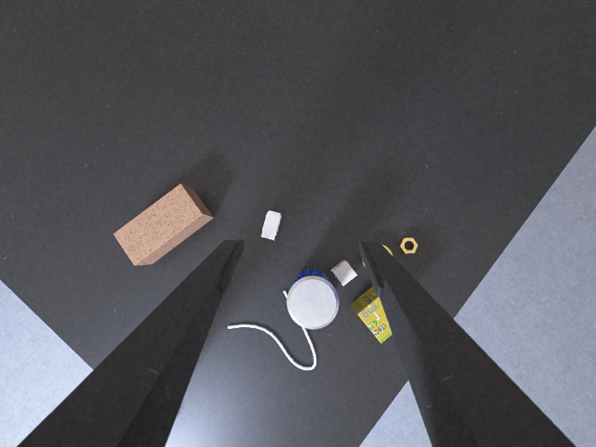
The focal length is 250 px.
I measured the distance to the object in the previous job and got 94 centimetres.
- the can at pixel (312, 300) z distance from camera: 32 centimetres
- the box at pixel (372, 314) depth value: 37 centimetres
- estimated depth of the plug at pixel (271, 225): 44 centimetres
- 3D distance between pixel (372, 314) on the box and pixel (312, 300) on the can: 11 centimetres
